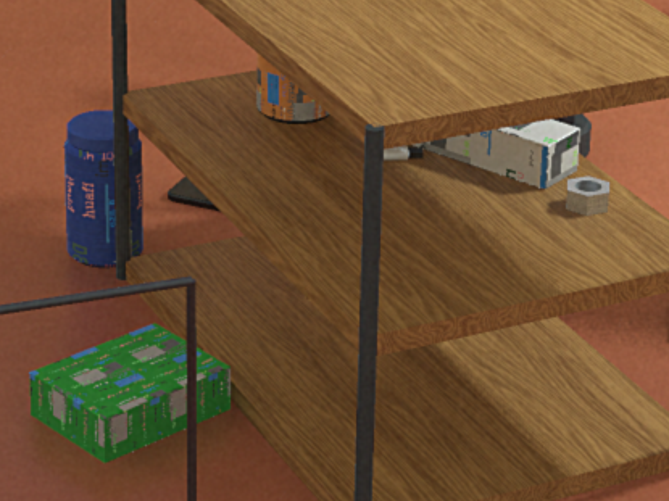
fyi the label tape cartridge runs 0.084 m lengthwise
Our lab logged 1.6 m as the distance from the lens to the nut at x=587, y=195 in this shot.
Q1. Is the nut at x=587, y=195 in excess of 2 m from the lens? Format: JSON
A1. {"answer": false}

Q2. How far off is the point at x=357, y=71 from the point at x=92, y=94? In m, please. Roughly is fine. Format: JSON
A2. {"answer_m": 0.7}

